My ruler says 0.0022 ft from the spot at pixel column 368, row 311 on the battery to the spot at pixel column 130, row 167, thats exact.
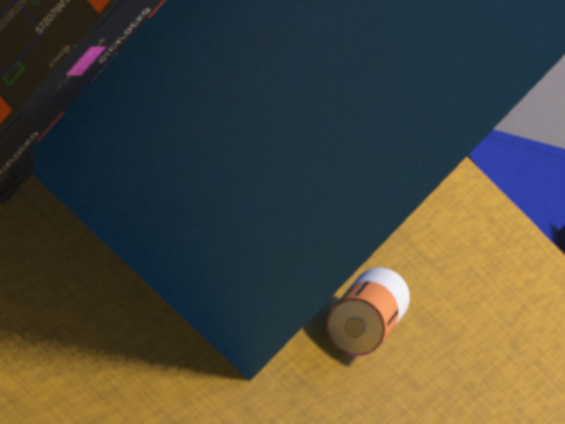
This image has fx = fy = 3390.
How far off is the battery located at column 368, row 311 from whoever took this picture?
around 4.7 ft
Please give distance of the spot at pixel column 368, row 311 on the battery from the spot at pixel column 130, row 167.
0.0022 ft can't be right. It looks like about 0.5 ft.
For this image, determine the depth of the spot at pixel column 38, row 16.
around 4 ft
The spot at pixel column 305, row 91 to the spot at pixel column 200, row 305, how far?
around 0.3 ft
